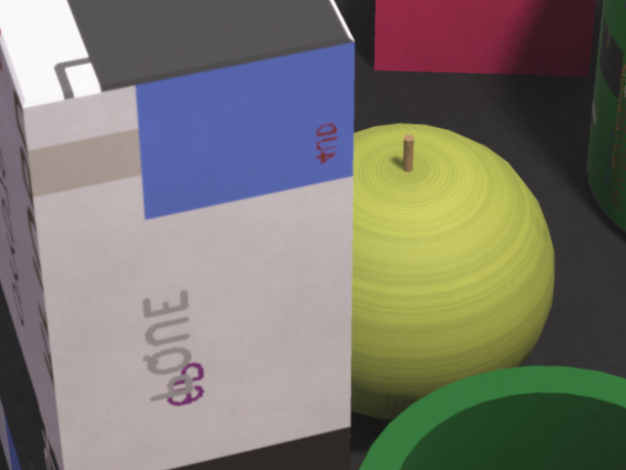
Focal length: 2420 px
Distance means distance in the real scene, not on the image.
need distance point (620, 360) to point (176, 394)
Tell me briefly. Straight line: 0.204 meters.
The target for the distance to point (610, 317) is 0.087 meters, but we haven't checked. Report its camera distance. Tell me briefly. 0.659 meters from the camera.
